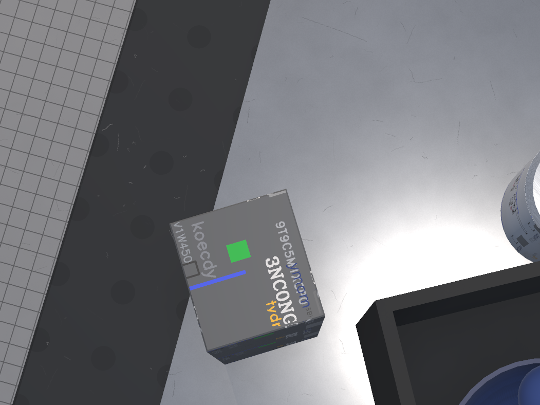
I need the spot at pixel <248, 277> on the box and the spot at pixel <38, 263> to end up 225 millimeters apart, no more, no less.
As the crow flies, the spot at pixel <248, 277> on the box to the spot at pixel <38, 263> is 983 millimeters.
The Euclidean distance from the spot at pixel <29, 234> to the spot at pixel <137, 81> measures 750 millimeters.
